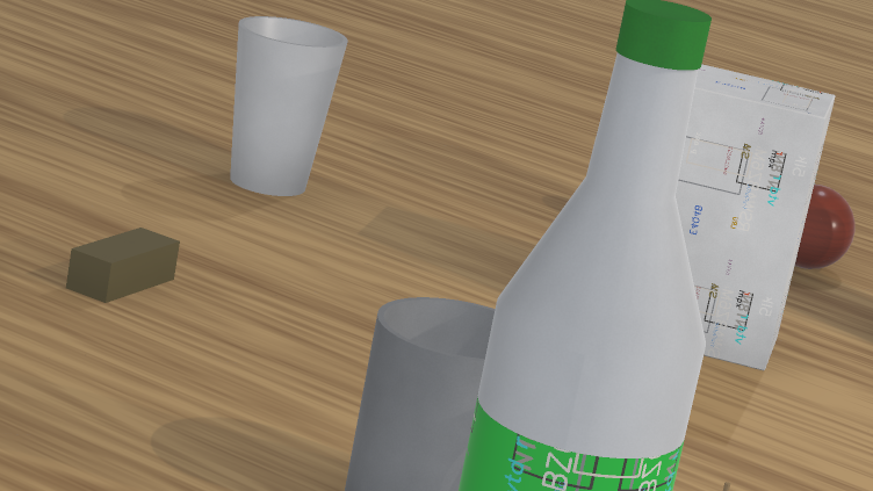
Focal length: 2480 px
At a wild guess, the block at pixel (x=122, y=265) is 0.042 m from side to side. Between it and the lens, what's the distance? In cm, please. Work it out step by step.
Actual size ≈ 3.5 cm
Endpoints: (114, 236), (131, 293)
Size in the image = √((131 - 114)² + (293 - 236)²) = 59 px
Distance from the camera = focal length · actual size / size in the image = 2480 · 3.5 / 59 = 147.1 cm
